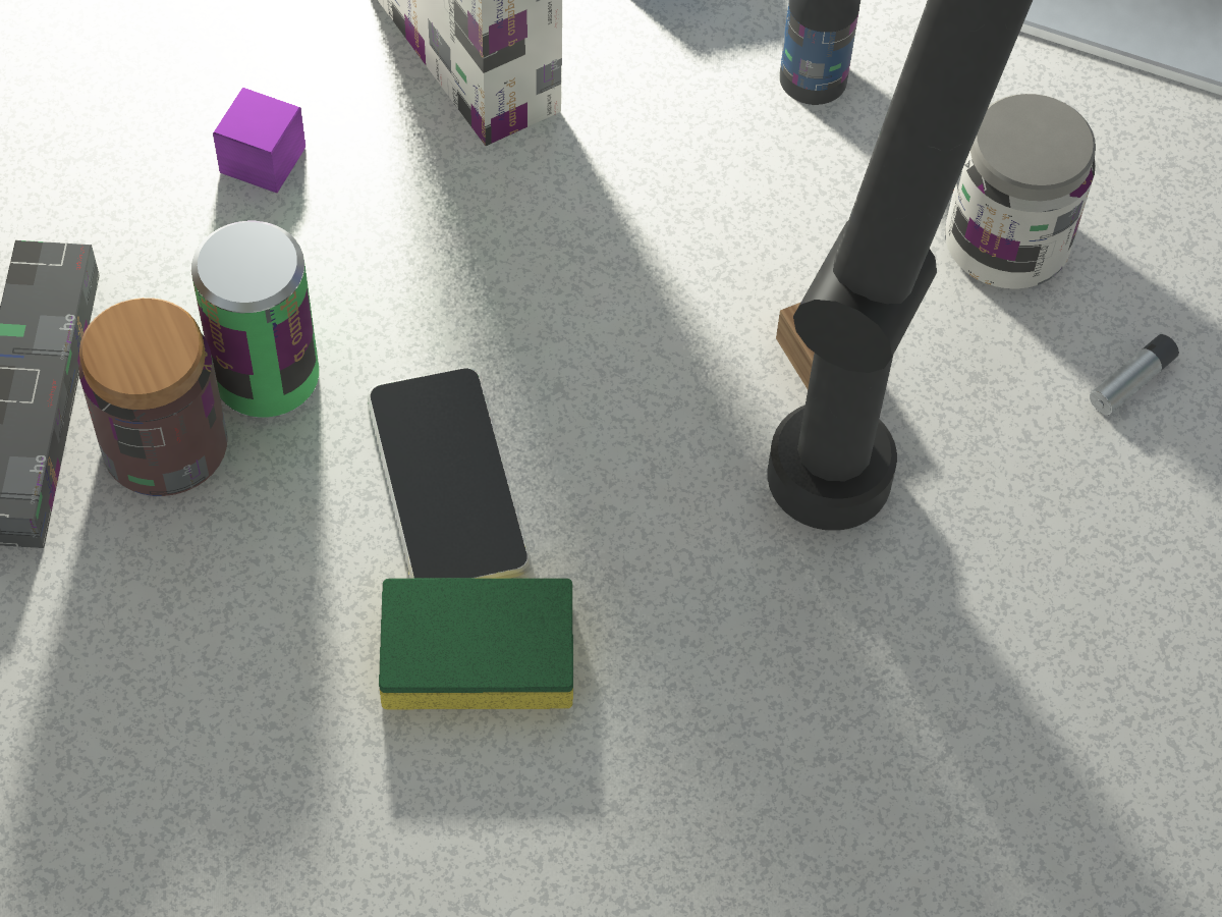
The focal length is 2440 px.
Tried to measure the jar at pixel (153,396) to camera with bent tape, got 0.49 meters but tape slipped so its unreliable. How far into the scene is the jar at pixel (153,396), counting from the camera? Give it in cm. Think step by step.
Actual size ≈ 12.4 cm
Edge pixels: (126, 301), (182, 492)
Size in the image = √((182 - 126)² + (492 - 301)²) = 199 px
Depth = focal length · actual size / size in the image = 2440 · 12.4 / 199 = 152.0 cm
